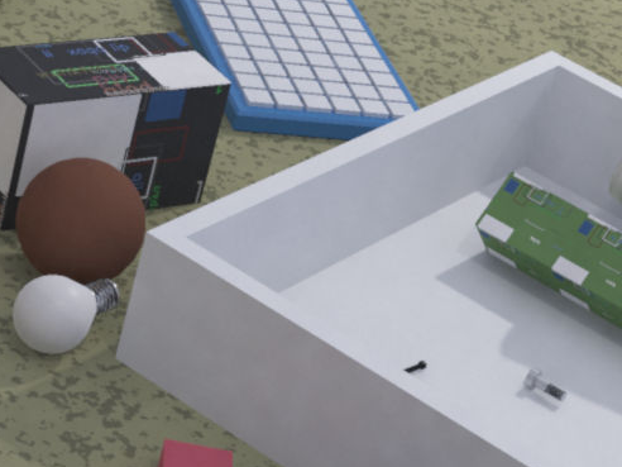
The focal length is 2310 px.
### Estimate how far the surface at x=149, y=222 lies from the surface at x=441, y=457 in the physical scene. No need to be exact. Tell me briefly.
Somewhere around 0.29 metres.

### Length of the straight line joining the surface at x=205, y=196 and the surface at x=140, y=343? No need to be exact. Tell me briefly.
That's roughly 0.19 metres.

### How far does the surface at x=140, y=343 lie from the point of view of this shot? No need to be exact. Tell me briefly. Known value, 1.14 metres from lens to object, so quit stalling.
1.14 metres.

